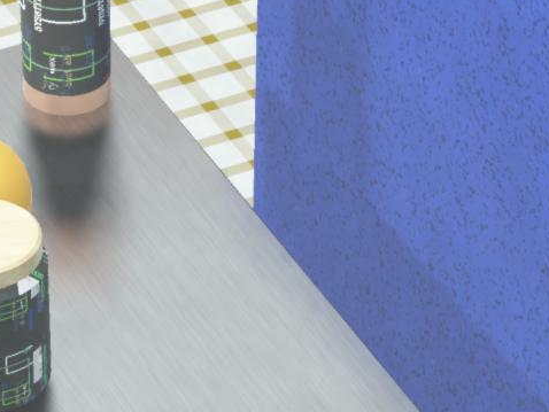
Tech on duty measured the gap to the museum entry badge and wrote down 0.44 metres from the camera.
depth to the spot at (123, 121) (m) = 2.06
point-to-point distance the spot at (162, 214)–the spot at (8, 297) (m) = 0.22
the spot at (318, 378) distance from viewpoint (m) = 1.86
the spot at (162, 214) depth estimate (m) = 1.98
